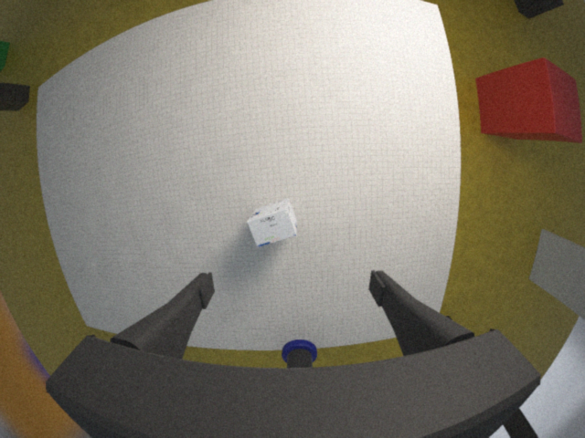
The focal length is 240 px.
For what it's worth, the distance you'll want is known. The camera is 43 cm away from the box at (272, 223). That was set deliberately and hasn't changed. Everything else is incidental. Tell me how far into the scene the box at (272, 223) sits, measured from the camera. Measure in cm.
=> 43 cm
